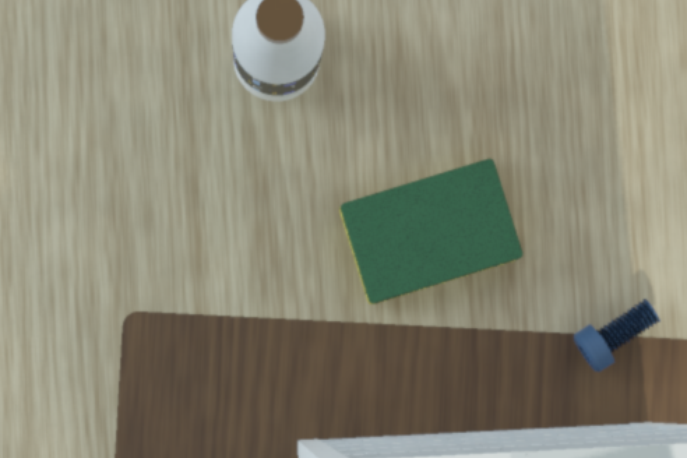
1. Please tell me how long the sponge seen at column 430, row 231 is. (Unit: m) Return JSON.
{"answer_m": 0.11}
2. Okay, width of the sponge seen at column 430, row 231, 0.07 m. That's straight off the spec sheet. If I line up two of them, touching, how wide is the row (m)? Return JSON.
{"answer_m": 0.14}
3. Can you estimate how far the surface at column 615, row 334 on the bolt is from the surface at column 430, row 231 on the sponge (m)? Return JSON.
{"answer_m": 0.14}
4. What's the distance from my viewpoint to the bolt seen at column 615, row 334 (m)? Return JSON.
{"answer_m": 2.07}
